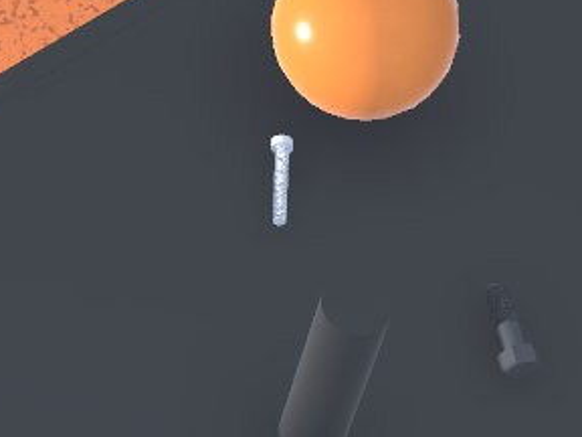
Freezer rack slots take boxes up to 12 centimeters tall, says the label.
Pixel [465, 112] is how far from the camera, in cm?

Estimated at 89.5cm.

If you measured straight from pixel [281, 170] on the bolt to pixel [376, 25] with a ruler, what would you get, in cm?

Somewhere around 6.3cm.

